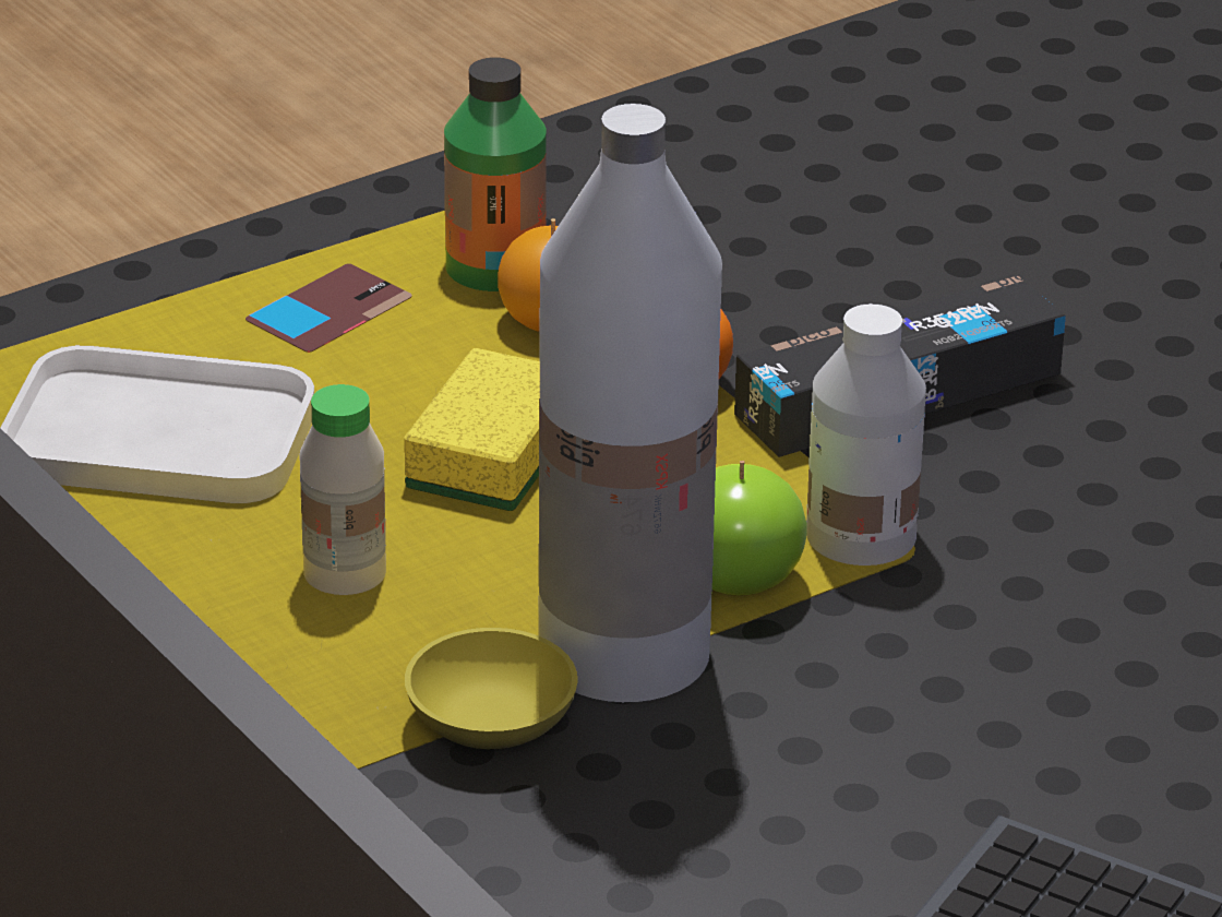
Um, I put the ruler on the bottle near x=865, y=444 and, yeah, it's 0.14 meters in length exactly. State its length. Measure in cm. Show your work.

Actual size ≈ 14.0 cm, as given
So the length is 14.0 cm.
